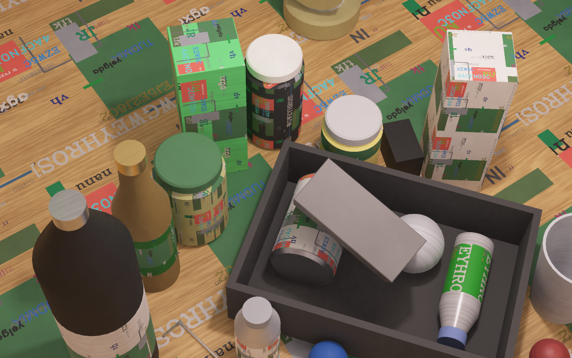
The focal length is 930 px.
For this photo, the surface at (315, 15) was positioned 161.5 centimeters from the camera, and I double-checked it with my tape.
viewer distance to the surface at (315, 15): 161.5 centimeters
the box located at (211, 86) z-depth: 129.7 centimeters
